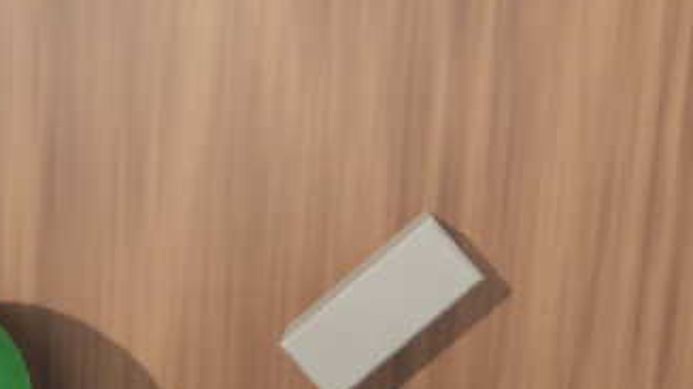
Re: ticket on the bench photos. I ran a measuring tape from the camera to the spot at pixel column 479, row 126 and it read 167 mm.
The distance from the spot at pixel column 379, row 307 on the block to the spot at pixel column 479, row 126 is 61 mm.
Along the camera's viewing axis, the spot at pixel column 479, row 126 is 167 mm out.
